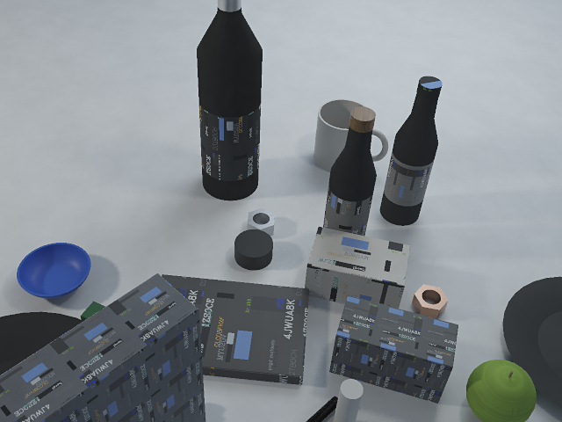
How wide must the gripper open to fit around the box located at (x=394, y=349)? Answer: Roughly 13.1 centimetres
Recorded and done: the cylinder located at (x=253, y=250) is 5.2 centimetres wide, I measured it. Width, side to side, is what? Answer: 5.2 centimetres
